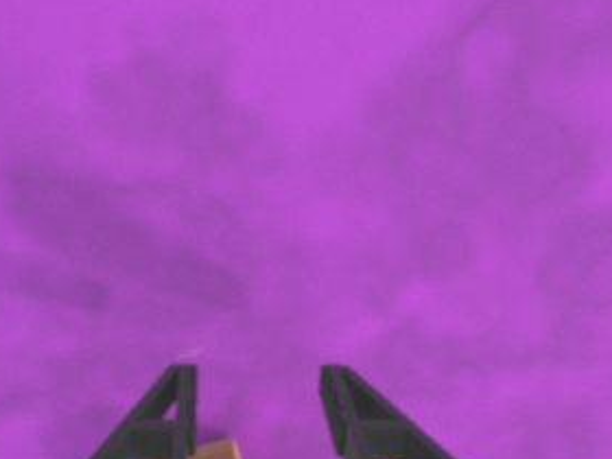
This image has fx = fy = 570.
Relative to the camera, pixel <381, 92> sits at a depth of 10.4 cm.
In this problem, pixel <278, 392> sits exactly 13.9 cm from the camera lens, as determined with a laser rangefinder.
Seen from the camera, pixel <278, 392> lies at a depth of 13.9 cm.
